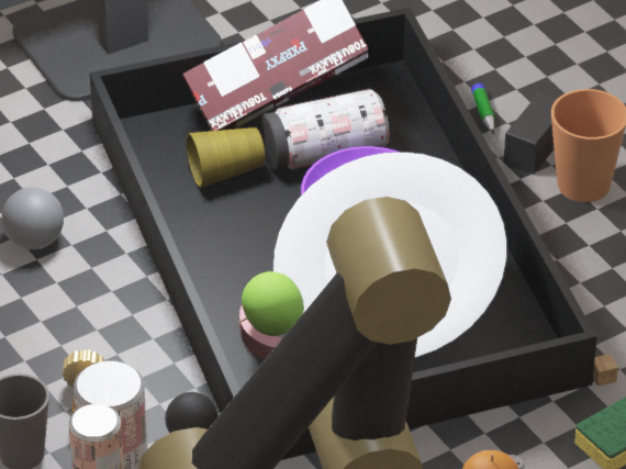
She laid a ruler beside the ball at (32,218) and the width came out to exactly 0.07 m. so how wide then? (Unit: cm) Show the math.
Physical span = 7.0 cm (from the question)
Answer: 7.0 cm
